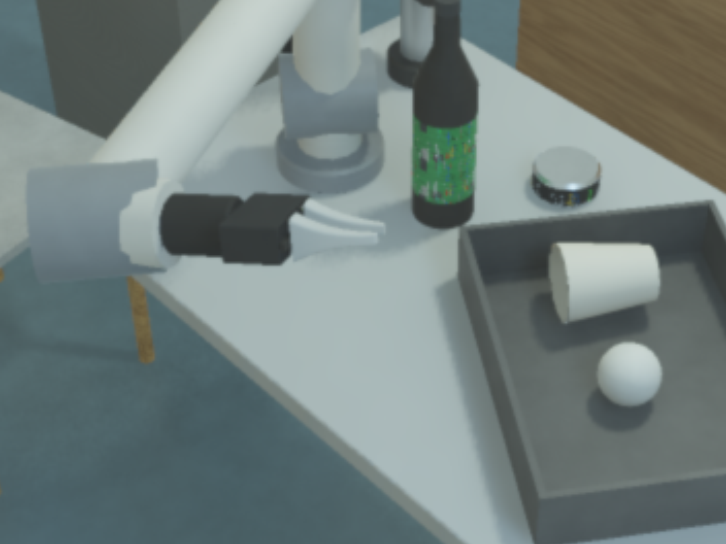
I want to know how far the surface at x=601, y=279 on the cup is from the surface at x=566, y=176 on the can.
0.2 m.
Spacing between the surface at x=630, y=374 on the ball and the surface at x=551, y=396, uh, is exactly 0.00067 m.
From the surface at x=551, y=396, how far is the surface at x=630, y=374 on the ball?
0.00067 m can't be right. It looks like about 0.1 m.
